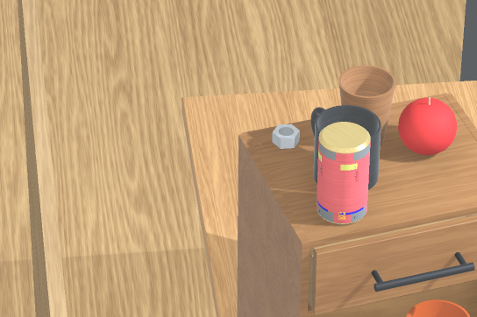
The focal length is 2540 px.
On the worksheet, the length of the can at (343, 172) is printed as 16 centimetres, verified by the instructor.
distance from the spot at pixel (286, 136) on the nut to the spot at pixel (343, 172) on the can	24 centimetres
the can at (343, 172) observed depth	389 centimetres
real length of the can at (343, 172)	16 centimetres
